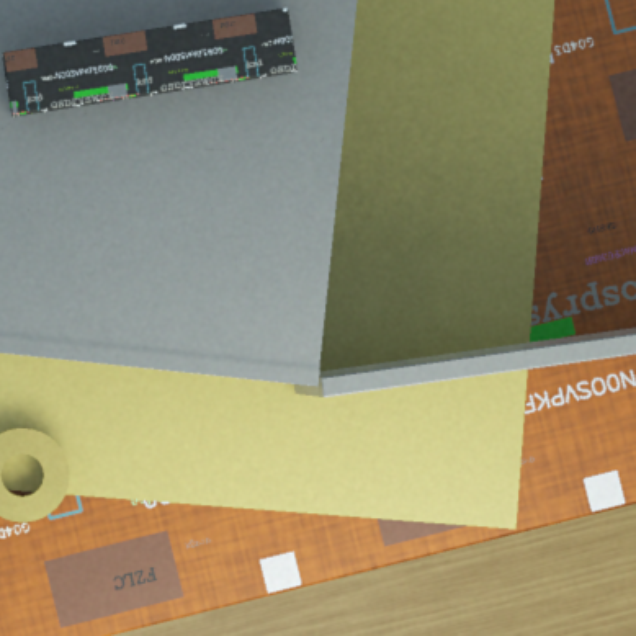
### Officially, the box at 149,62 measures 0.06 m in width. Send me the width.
0.06 m.

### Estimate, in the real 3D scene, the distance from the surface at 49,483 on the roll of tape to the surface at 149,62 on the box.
Around 0.53 m.

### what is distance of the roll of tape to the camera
Around 4.16 m.

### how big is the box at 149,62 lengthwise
Around 0.27 m.

